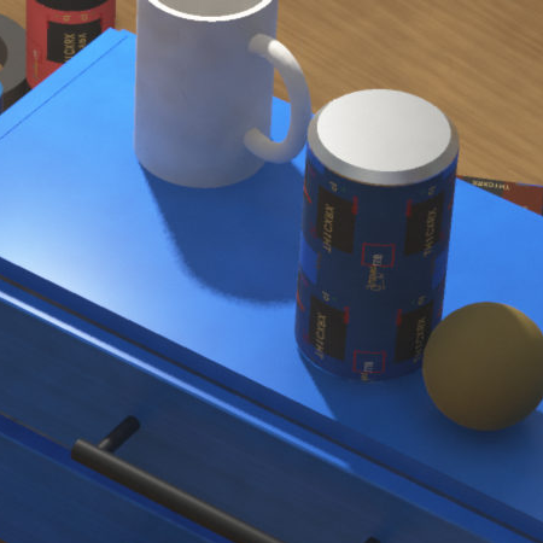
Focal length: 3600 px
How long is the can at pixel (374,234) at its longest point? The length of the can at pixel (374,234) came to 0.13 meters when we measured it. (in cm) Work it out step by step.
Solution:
Physical size = 13.0 cm (from the question)
No estimate is needed, so the answer is 13.0 cm.
